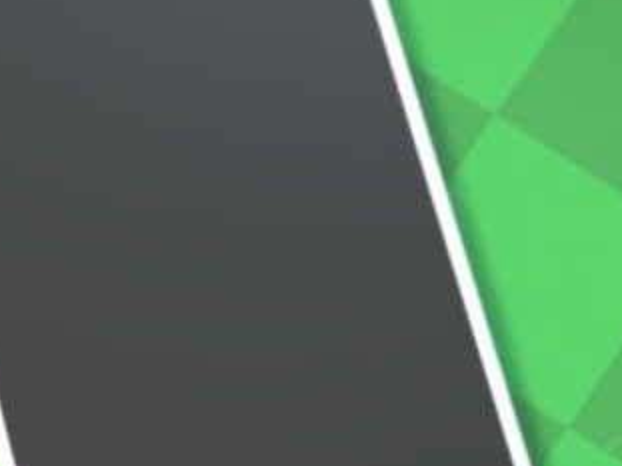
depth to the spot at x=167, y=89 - 40.6 cm
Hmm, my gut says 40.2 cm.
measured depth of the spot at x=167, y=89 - 40.6 cm
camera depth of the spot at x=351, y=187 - 40.2 cm
